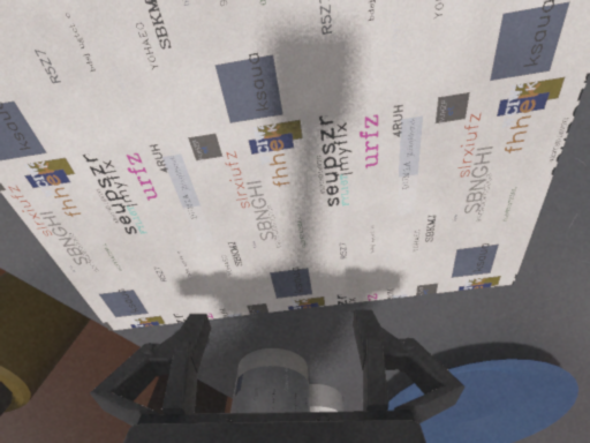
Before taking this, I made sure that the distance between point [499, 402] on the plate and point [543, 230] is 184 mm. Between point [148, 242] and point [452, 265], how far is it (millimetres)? 176 mm
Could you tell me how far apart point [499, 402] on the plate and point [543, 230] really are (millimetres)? 184 mm
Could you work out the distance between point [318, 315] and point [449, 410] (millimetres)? 176 mm
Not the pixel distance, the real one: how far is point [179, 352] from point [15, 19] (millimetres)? 137 mm
